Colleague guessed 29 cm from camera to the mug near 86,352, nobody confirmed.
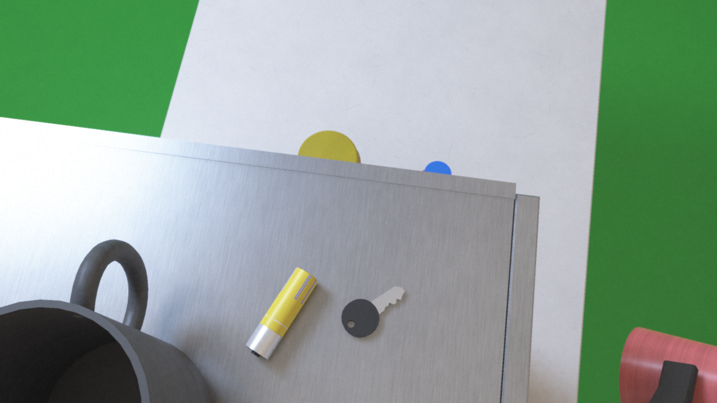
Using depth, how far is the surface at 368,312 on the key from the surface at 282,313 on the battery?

approx. 4.7 cm

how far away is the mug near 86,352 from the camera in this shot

approx. 36.6 cm

